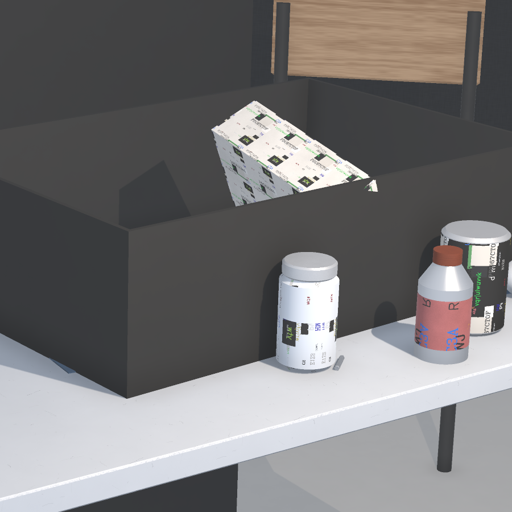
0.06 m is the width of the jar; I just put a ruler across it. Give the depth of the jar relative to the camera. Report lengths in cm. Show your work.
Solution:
True size = 6.0 cm (given)
Edge pixels: (277, 311), (337, 313)
Size in the image = √((337 - 277)² + (313 - 311)²) = 60 px
Focal length ≈ 1780 px
Depth = focal length × true size / size in the image = 1780 × 6.0 / 60 = 178.0 cm
